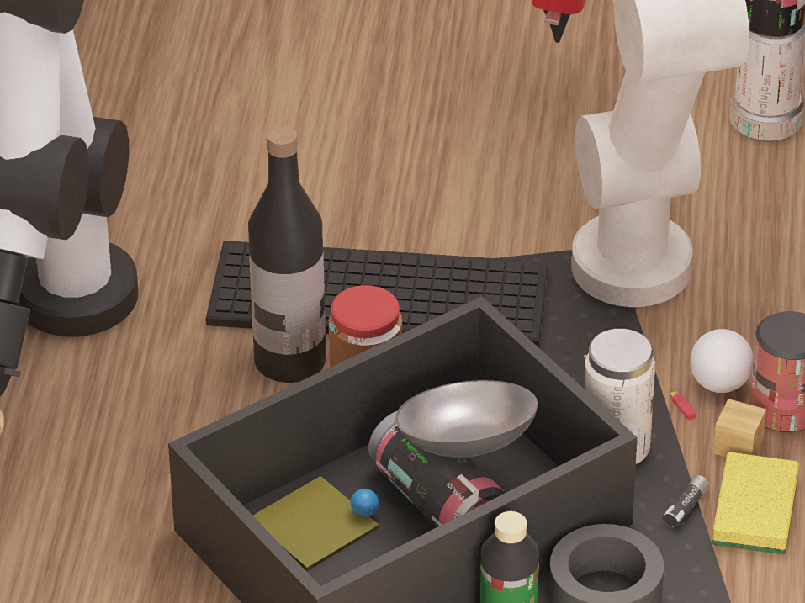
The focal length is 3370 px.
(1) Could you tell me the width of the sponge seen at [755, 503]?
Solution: 0.07 m
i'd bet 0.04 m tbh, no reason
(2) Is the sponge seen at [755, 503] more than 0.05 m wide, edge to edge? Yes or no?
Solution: Yes
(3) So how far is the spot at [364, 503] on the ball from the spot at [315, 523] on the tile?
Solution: 0.06 m
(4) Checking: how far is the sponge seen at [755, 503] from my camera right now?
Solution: 3.39 m
